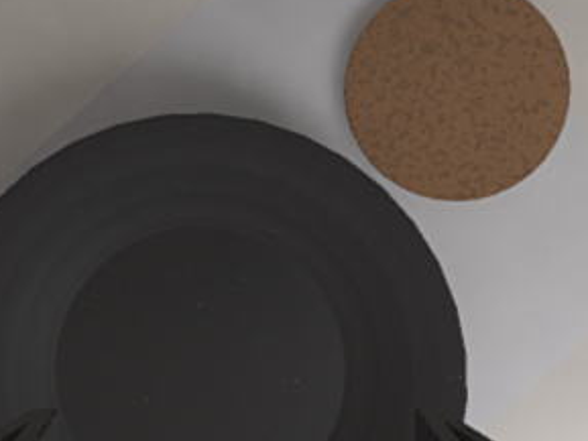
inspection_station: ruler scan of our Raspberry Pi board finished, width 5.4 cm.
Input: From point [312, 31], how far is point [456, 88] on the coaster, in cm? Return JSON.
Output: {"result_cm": 6.9}
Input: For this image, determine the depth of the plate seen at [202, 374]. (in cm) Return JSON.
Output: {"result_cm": 29.8}
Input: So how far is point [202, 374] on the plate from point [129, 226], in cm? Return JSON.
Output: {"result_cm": 7.5}
